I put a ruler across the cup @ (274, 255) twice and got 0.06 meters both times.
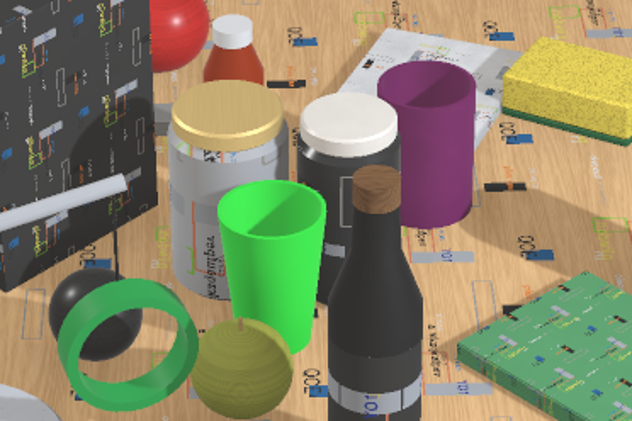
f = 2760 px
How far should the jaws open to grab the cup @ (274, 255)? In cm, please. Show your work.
Physical size ~ 6.0 cm (your figure)
There's nothing to calculate: the width is 6.0 cm.
